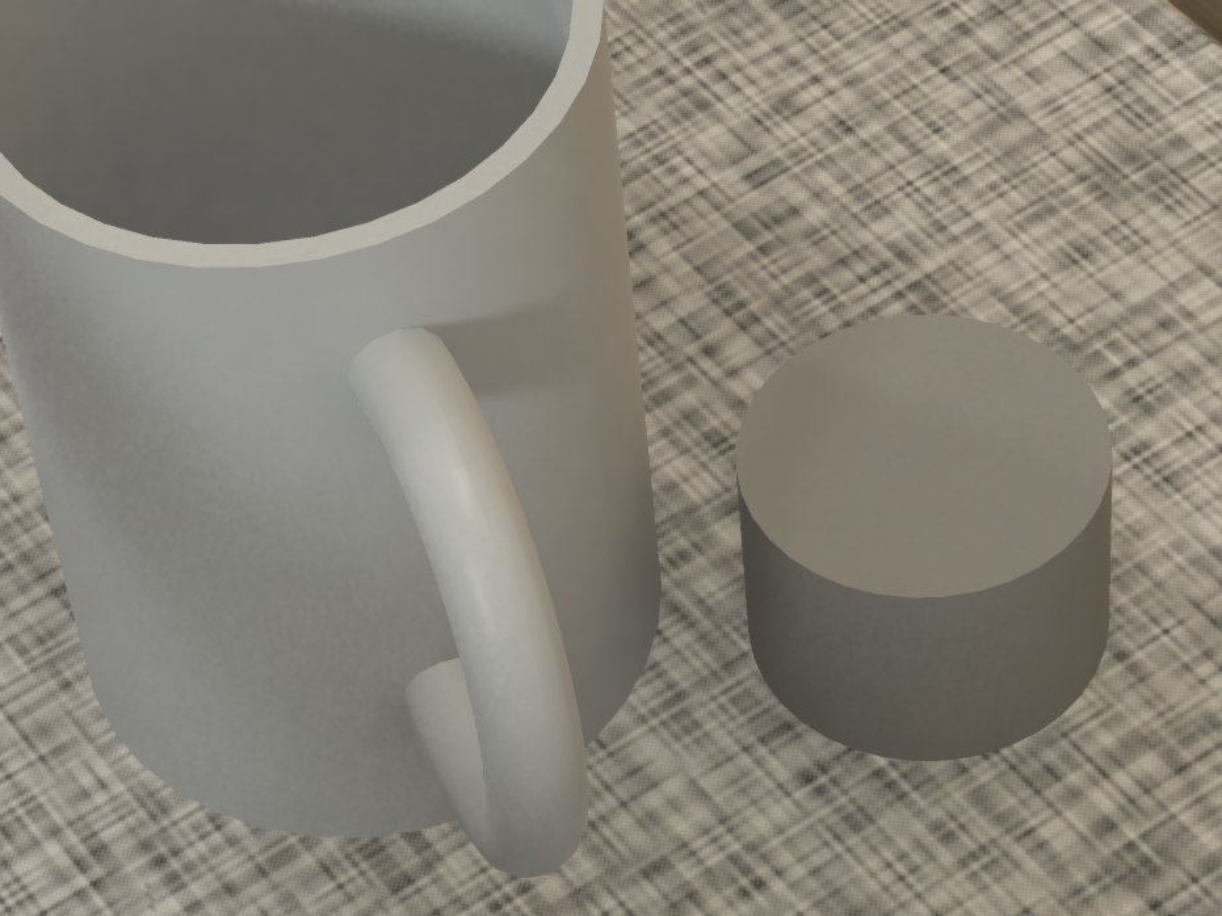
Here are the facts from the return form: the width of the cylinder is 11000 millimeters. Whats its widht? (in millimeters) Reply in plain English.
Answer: 11000 millimeters can't be right. It looks like about 38 millimeters.
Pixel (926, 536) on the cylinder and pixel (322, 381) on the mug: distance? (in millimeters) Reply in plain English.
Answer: Somewhere around 74 millimeters.
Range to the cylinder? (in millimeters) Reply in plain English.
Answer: About 470 millimeters from the camera.
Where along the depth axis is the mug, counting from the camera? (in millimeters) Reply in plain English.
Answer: It's roughly 432 millimeters from the lens.
